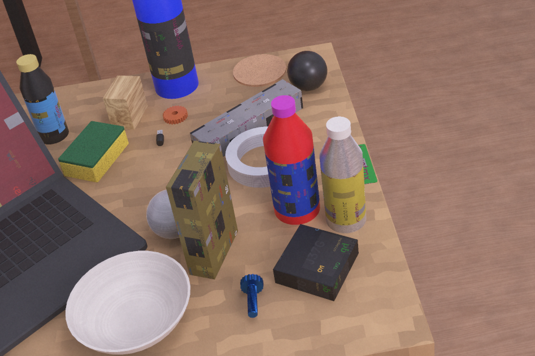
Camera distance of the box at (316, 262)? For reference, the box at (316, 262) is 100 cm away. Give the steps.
Depth ≈ 100.0 cm (as stated)
There's nothing to calculate: the depth is 100.0 cm.
